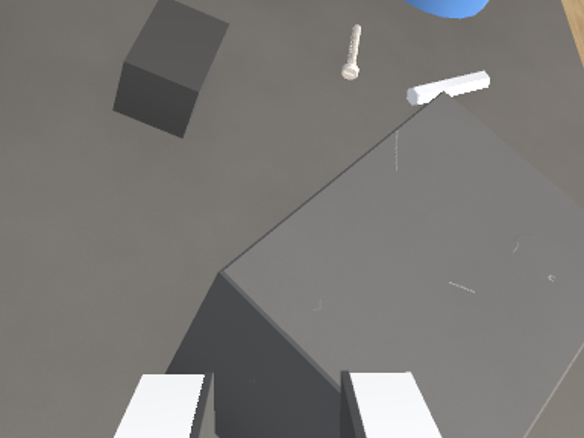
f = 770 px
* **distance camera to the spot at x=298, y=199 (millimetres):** 301
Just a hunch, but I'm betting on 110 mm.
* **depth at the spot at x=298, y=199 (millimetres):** 301
